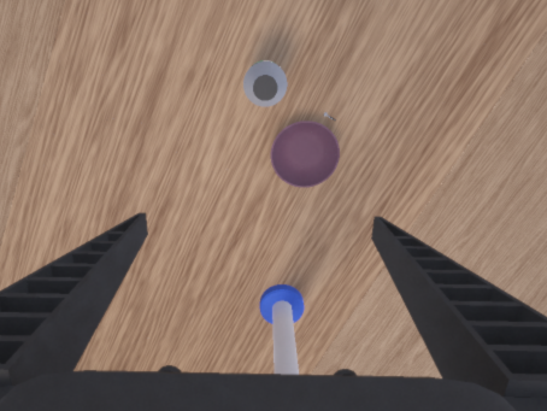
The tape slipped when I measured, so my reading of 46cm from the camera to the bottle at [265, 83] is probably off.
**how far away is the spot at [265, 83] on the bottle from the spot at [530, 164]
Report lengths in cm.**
about 163cm

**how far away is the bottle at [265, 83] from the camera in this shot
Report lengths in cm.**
about 42cm

